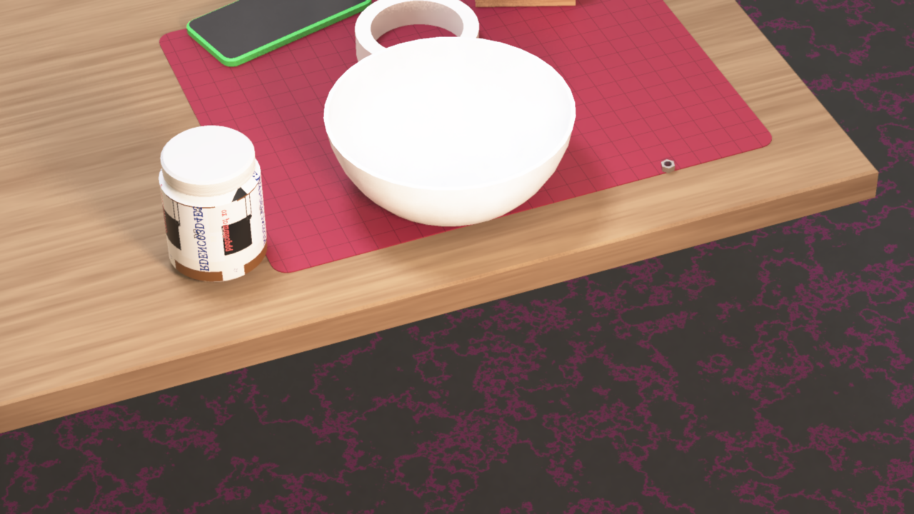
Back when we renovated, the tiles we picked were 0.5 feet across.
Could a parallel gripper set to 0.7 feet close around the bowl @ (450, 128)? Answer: yes
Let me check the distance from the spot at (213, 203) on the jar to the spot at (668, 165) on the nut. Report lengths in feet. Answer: My estimate is 1.2 feet.
